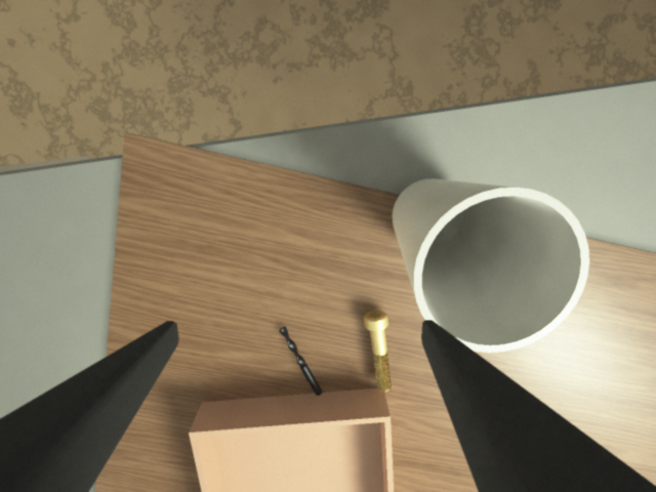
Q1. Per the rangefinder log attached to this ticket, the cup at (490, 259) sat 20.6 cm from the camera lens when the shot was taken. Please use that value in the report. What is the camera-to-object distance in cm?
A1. 20.6 cm

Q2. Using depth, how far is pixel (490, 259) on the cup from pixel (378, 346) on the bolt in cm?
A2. 9.4 cm

